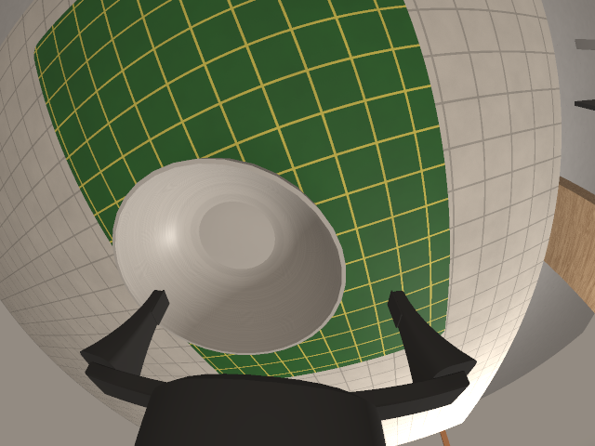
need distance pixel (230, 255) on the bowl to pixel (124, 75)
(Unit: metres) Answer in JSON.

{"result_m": 0.203}

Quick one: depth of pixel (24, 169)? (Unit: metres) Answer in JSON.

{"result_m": 0.195}

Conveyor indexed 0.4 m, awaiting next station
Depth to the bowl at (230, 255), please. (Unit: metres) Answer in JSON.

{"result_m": 0.247}

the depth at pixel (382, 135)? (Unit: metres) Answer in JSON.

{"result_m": 0.199}

